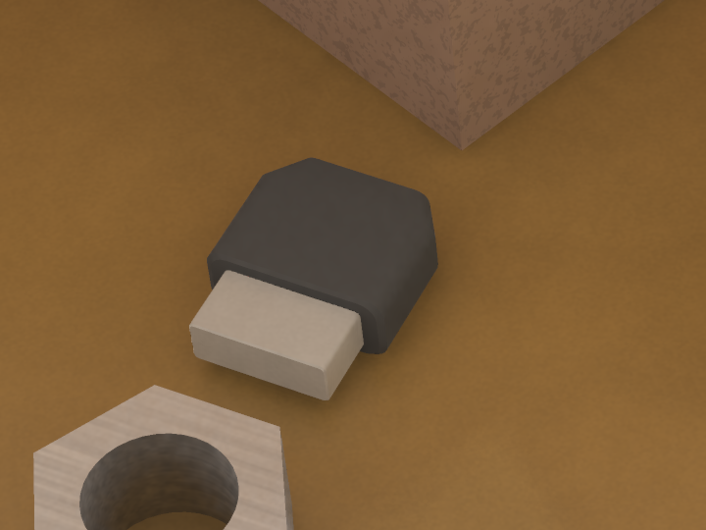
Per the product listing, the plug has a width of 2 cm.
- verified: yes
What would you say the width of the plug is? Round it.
2 cm, as you mentioned.
